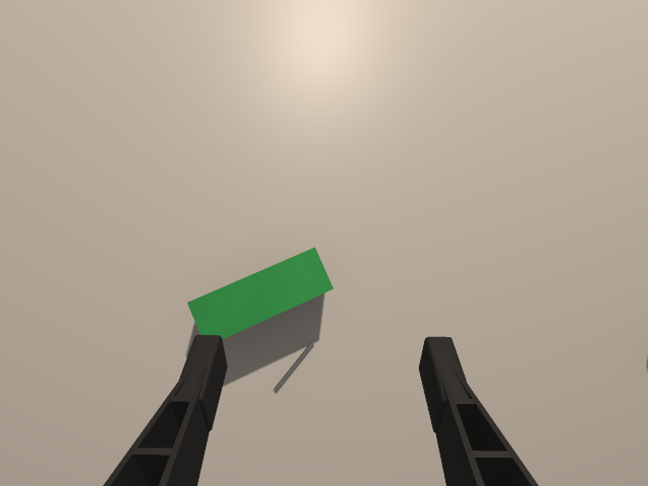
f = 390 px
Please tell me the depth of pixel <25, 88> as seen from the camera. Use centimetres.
32.1 centimetres
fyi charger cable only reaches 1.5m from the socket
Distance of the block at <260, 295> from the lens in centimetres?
27.8 centimetres
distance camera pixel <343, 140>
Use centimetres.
34.9 centimetres
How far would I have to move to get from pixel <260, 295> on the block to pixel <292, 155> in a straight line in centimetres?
13.1 centimetres
